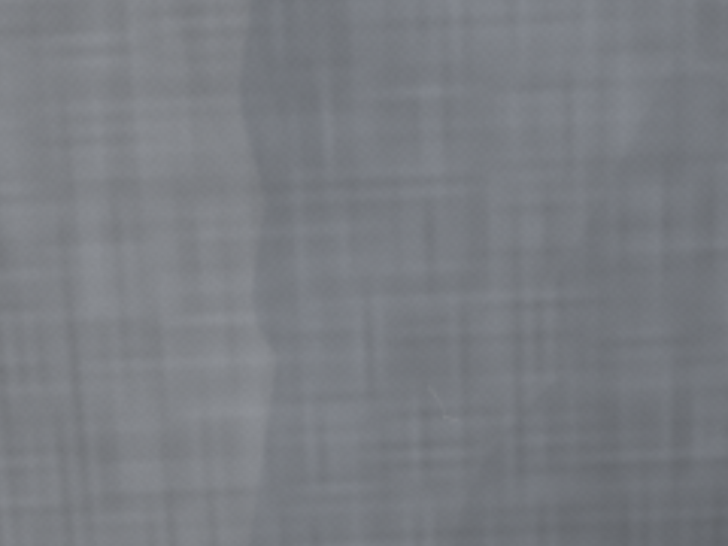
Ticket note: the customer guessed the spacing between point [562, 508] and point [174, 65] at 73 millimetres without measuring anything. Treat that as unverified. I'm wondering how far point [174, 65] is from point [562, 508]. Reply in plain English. roughly 120 millimetres
